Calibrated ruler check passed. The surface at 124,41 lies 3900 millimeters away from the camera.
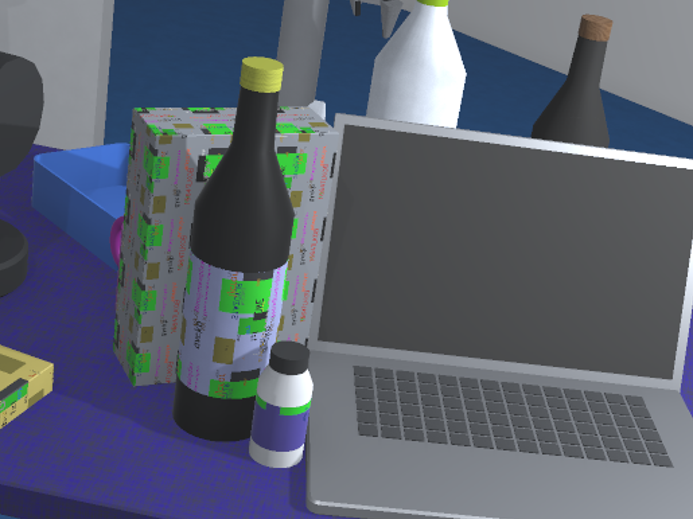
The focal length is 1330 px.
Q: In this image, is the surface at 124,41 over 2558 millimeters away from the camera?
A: Yep
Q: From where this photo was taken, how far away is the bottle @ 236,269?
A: 838 millimeters
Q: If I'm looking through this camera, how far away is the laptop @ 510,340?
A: 1015 millimeters
